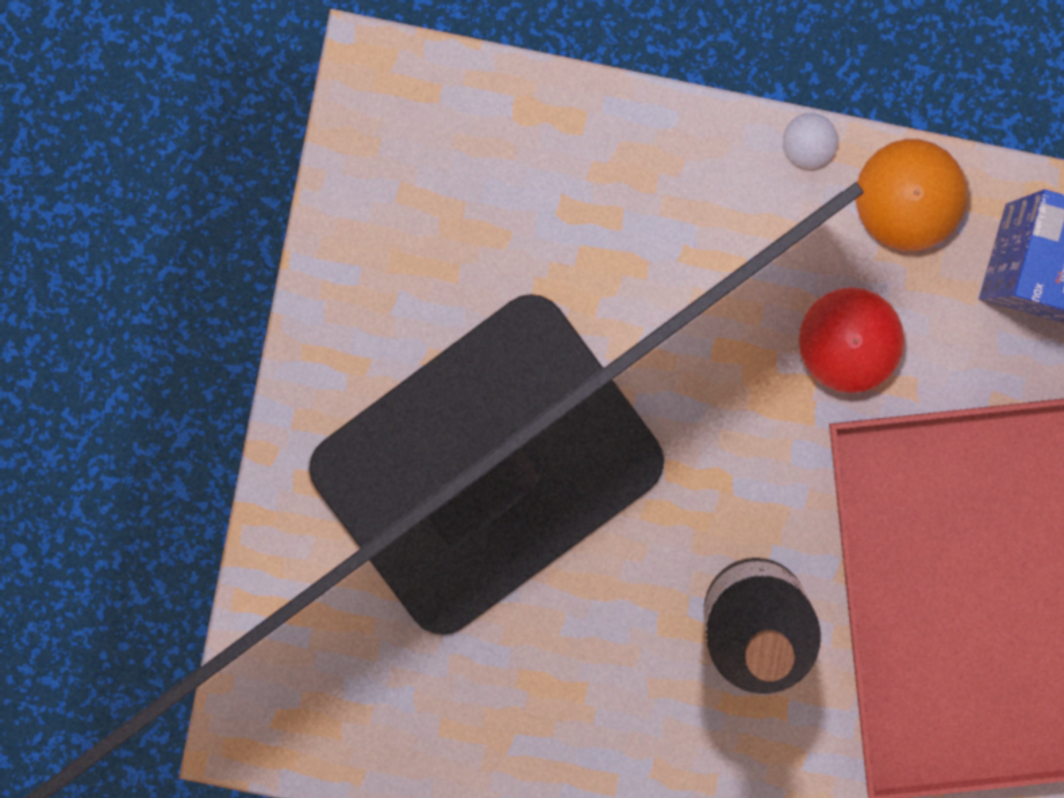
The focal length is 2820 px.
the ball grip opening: 0.04 meters.
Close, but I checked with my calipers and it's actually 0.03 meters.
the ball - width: 0.03 meters.
